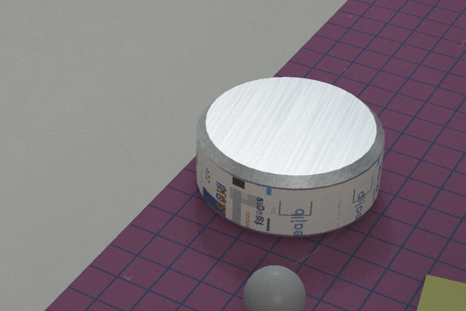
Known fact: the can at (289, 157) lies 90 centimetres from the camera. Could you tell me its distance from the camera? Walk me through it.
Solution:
Distance = 90.0 cm (from the question)
Answer: 90.0 cm
